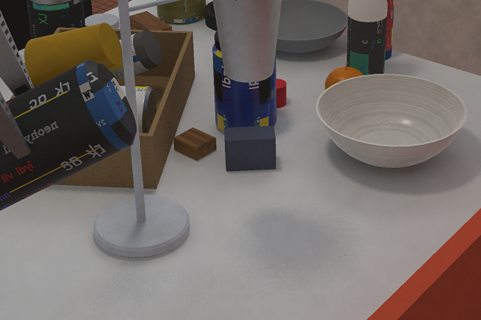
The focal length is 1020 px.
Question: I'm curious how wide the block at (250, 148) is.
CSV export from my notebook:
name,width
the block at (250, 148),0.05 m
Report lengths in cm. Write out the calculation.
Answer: Physical span ≈ 5.0 cm (your figure)
So the width is 5.0 cm.
